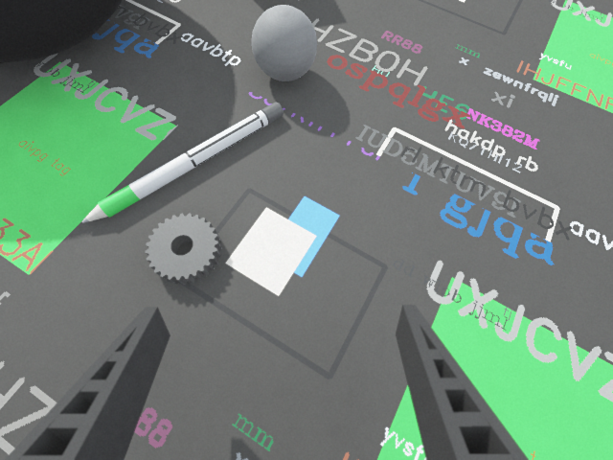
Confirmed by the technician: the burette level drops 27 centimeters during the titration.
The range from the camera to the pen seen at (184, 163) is 17 centimeters.
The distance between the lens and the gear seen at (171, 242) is 15 centimeters.
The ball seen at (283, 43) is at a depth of 17 centimeters.
